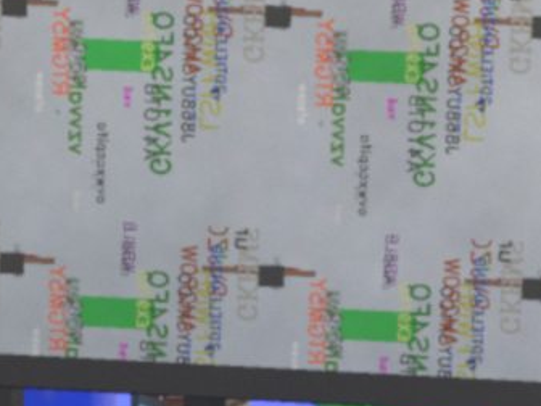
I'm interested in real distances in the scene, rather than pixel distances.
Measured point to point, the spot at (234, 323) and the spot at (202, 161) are 0.05 m apart.
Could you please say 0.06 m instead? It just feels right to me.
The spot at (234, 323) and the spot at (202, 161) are 0.05 m apart.
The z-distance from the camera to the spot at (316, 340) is 1.23 m.
